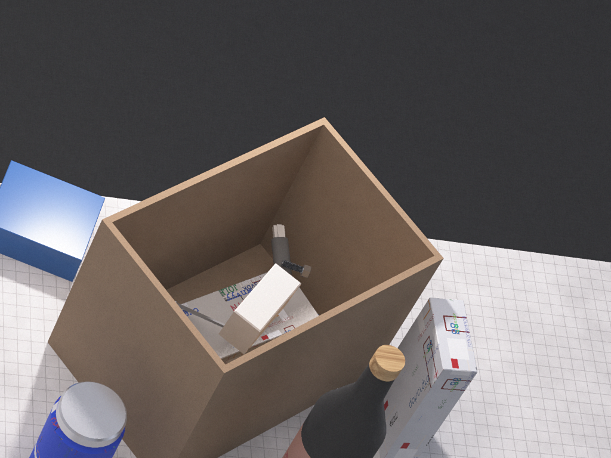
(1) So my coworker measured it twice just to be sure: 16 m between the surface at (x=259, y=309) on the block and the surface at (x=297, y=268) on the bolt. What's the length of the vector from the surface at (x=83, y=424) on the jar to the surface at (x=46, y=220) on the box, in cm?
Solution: ~31 cm
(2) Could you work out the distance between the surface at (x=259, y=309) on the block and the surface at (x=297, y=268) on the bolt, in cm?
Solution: Roughly 16 cm. The 16 m figure must have the wrong number or unit.
